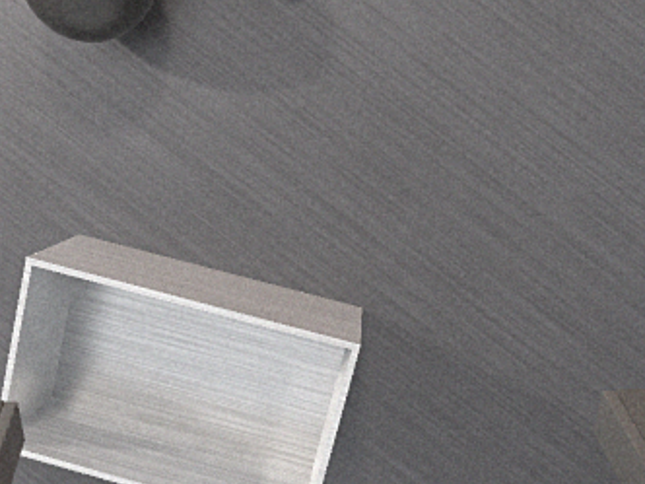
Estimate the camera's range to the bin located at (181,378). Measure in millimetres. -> The bin located at (181,378) is at a depth of 355 mm.
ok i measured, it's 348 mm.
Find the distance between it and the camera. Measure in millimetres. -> The bin located at (181,378) has a depth from the camera of 348 mm.
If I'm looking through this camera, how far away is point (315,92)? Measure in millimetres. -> Measured from the camera, point (315,92) is 333 mm away.
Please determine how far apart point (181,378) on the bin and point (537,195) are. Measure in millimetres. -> The vector from point (181,378) on the bin to point (537,195) has a length of 151 mm.
